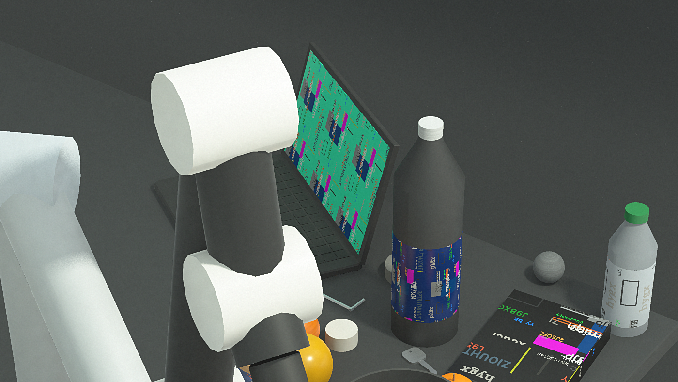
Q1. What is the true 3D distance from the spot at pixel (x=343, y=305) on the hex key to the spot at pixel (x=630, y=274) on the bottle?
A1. Roughly 0.38 m in a straight line.

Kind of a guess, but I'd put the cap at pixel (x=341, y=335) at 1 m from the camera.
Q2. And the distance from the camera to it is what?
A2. Somewhere near 2.17 m.

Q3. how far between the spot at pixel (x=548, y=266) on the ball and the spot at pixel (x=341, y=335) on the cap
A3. Straight line: 0.31 m.

